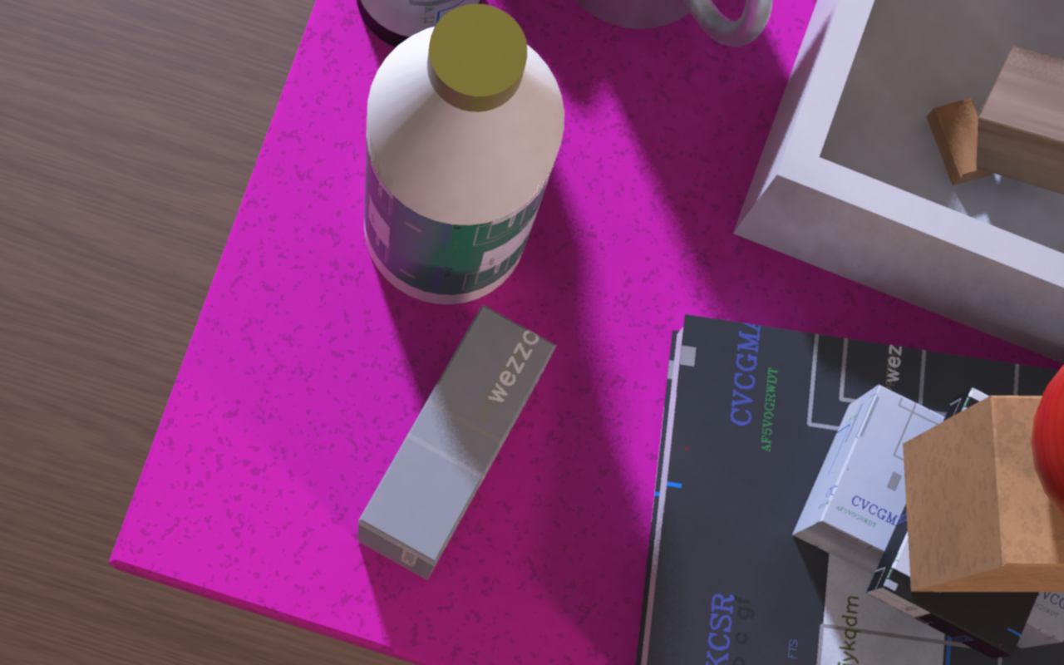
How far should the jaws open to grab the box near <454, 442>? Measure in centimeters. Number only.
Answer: 3.1
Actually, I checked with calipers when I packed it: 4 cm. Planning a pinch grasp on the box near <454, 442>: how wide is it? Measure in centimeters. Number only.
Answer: 4
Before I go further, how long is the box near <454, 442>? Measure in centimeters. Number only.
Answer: 12.9
